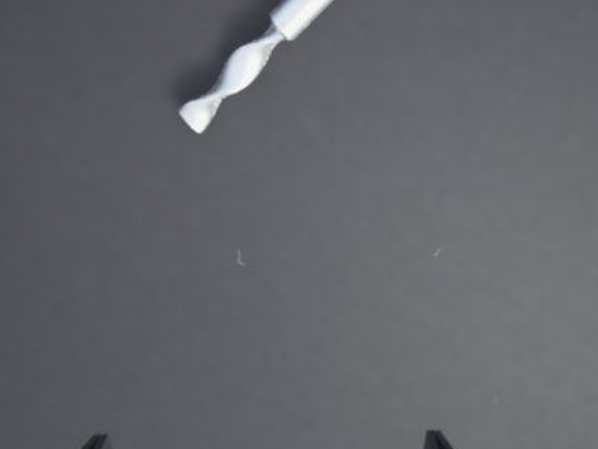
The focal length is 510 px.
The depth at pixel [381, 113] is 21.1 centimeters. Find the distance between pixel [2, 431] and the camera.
31.5 centimeters.
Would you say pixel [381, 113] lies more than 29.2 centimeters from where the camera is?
No.
